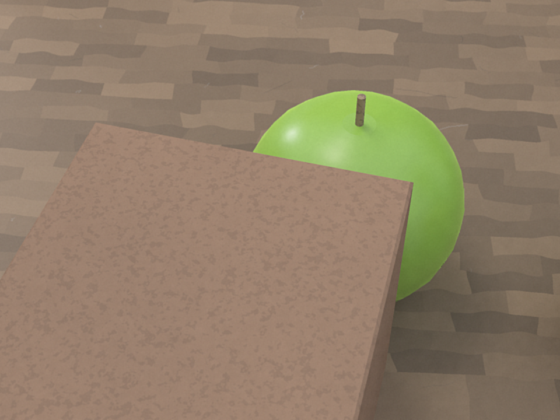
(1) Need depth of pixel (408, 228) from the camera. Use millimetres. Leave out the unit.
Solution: 258
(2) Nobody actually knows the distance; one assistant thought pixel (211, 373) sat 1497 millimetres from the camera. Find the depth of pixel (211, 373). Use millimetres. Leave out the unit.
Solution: 187
